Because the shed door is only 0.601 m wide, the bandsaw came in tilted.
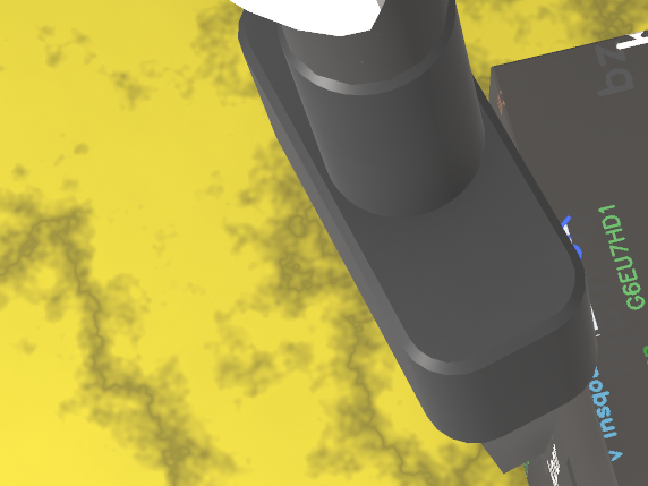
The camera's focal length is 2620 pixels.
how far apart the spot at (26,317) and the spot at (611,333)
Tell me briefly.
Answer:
Somewhere around 0.32 m.
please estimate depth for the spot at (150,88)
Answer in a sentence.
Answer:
Its depth is about 1.08 m.
